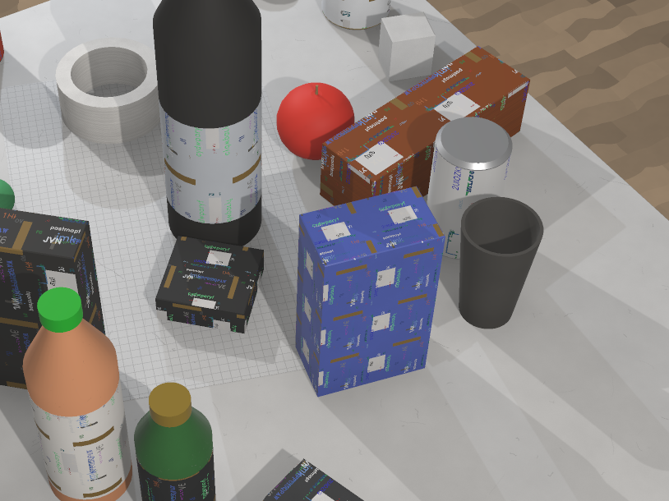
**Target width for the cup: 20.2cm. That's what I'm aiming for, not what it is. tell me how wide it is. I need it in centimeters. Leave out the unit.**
5.8

